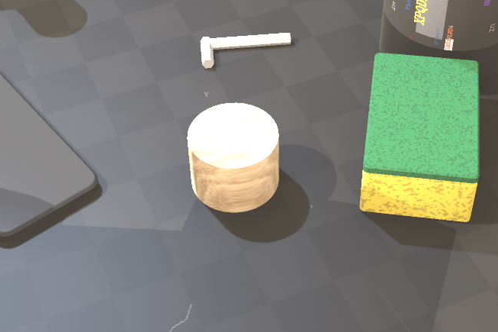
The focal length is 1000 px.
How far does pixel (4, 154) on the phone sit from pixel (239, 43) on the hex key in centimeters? 17.7cm
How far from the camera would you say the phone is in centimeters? 61cm
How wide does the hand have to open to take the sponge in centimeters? 6.3cm
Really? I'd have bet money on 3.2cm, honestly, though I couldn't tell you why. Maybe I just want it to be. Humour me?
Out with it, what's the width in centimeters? 6.3cm
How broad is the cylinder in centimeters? 5.2cm
